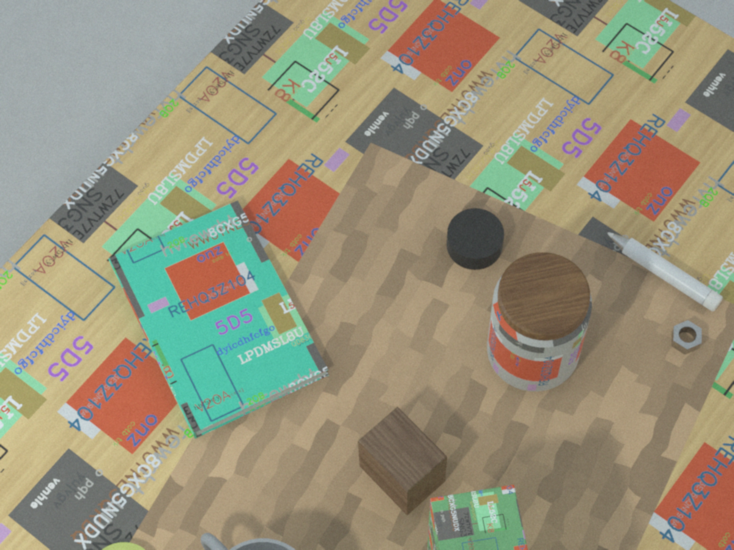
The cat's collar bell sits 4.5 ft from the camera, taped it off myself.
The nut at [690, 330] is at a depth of 4.8 ft.
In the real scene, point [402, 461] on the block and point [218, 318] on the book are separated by 0.8 ft, point to point.
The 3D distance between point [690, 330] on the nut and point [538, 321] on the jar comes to 0.7 ft.
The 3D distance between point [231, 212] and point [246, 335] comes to 0.4 ft.
